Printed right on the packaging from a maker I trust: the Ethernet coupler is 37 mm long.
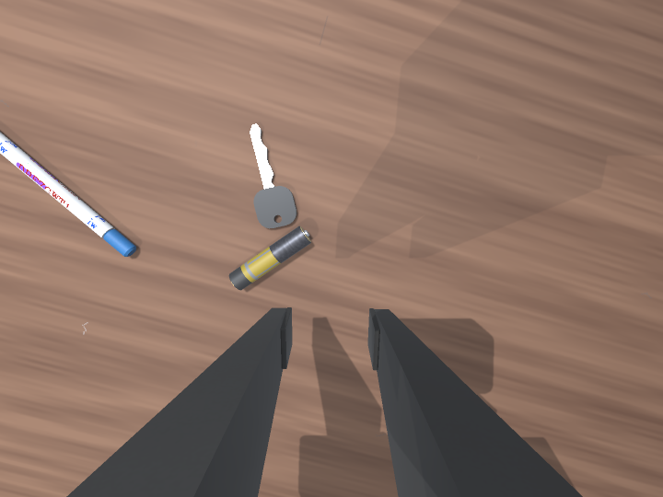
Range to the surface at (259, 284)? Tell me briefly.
169 mm from the camera.

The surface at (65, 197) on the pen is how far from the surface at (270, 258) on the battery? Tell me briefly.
Approximately 103 mm.

